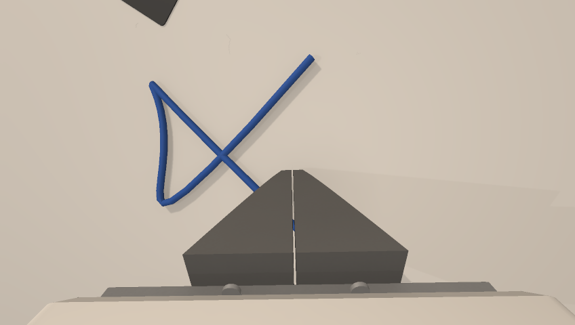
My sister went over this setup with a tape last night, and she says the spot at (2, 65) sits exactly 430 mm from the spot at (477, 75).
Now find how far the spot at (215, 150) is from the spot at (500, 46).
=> roughly 198 mm
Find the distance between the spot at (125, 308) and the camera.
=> roughly 61 mm
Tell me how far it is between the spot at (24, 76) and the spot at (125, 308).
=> roughly 308 mm
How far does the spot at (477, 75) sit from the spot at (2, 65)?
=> 430 mm
